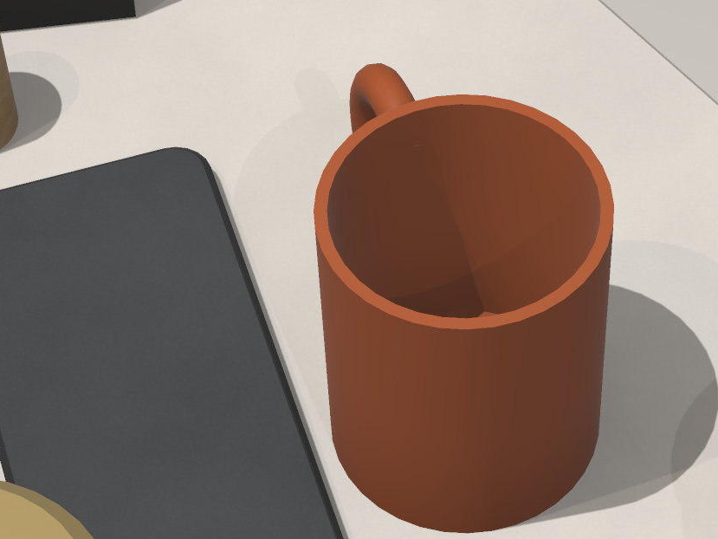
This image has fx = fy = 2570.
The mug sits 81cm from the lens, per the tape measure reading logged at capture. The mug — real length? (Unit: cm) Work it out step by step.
Depth ≈ 81.0 cm, as given
Edge pixels: (441, 530), (472, 95)
Apparent size = sqrt((472 - 441)^2 + (530 - 95)^2) = 436 px
Actual size = depth * apparent size / focal length = 81.0 * 436 / 2570 = 13.7 cm
